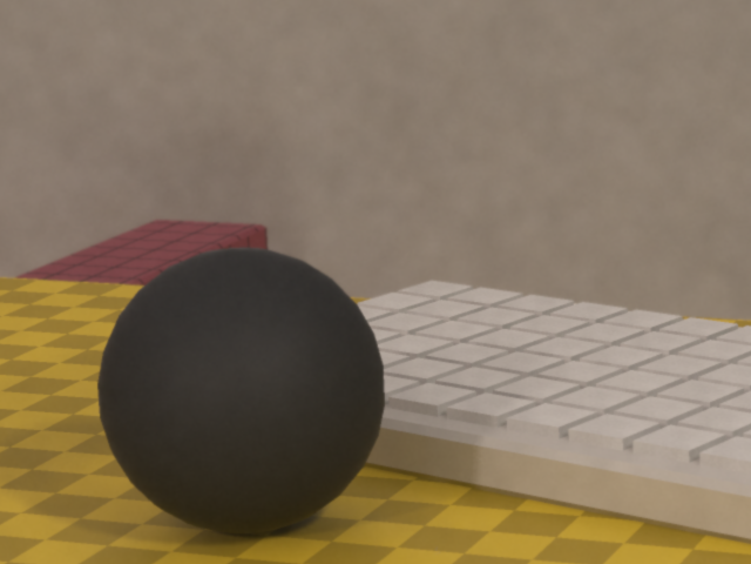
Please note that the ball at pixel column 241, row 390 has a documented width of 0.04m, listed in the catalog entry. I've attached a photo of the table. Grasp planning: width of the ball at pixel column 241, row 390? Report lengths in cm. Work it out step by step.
True size = 4.0 cm (given)
Answer: 4.0 cm
